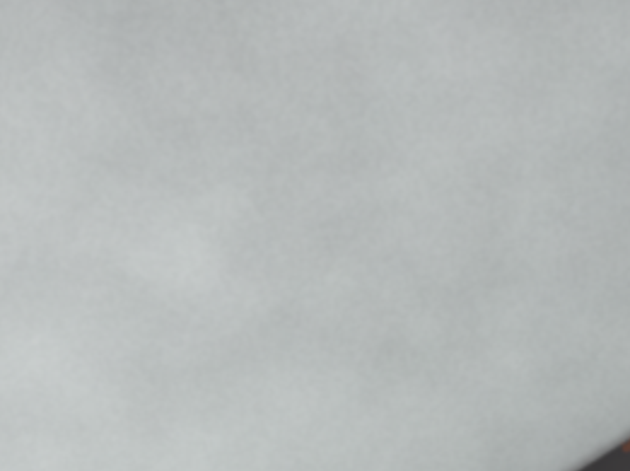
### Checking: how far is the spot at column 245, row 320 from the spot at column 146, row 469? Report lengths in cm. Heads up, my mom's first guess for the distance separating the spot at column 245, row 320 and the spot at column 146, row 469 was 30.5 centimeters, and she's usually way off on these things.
3.1 centimetres.

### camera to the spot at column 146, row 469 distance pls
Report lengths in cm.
17.4 centimetres.

